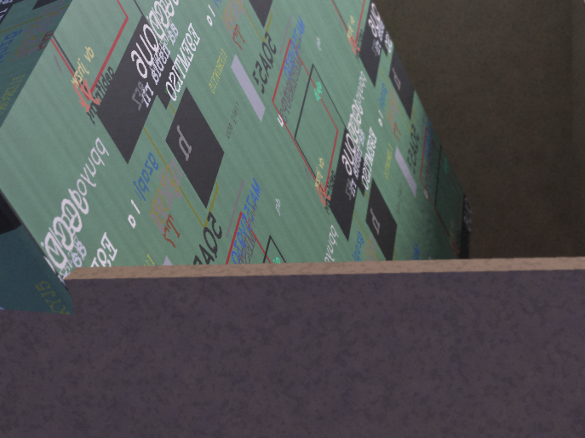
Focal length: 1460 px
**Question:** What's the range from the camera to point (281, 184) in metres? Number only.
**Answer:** 0.3

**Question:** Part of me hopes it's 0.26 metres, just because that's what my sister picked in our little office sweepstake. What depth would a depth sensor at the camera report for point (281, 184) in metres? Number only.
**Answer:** 0.3

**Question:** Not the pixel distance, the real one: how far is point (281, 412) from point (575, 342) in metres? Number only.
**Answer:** 0.043

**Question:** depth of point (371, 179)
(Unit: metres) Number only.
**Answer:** 0.358

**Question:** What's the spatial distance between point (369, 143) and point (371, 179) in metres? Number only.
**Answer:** 0.012

